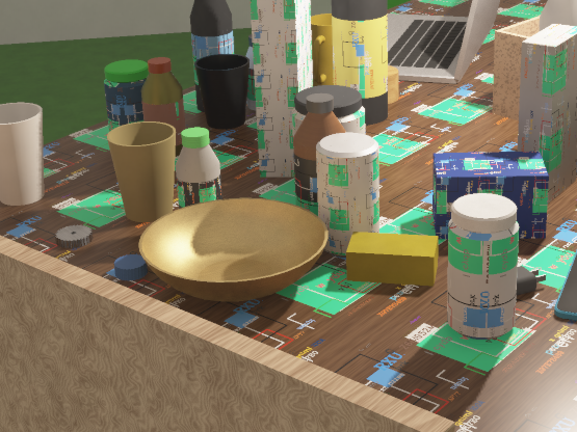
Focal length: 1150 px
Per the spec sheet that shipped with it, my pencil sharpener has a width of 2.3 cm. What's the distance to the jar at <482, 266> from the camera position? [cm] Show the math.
True span: about 6.2 cm
Endpoints: (448, 265), (517, 266)
Span in the image = sqrt((517 - 448)^2 + (266 - 265)^2) = 69 px
Depth = focal length * true span / span in the image = 1150 * 6.2 / 69 = 103.3 cm
